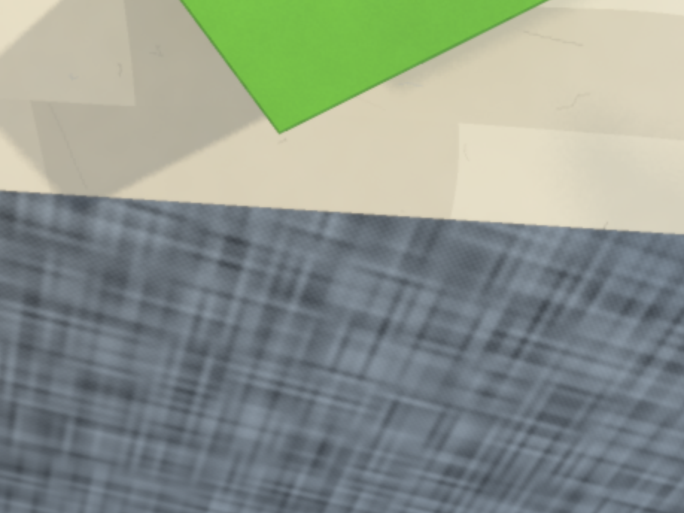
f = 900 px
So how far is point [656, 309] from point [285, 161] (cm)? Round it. 15 centimetres
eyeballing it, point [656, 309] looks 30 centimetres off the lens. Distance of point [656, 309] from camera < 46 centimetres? yes
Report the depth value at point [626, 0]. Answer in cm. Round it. 25 centimetres
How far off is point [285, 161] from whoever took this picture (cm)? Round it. 30 centimetres
